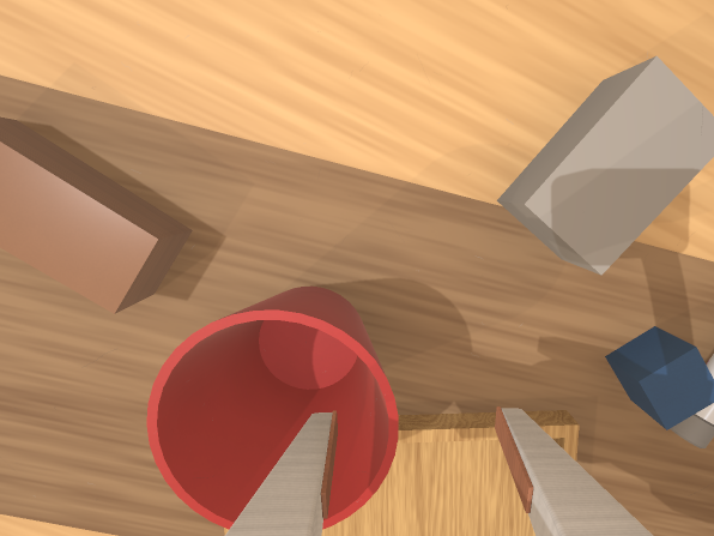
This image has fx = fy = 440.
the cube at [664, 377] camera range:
18 centimetres
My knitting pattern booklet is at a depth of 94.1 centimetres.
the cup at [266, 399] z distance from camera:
19.6 centimetres
